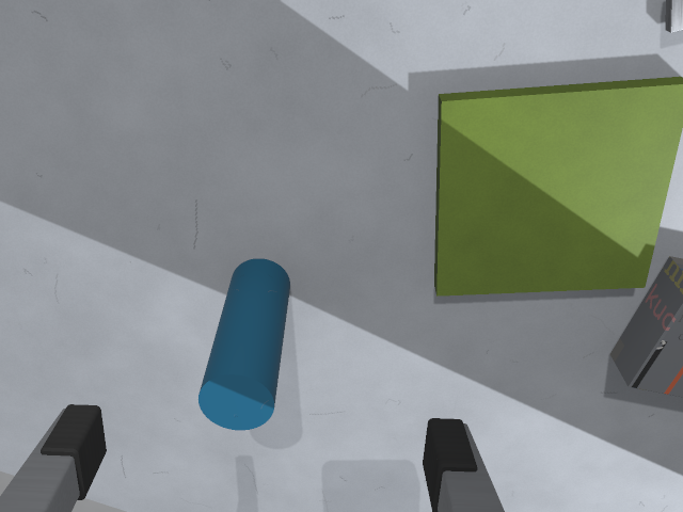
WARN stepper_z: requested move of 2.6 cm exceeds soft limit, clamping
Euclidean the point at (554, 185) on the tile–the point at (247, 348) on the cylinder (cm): 13.8
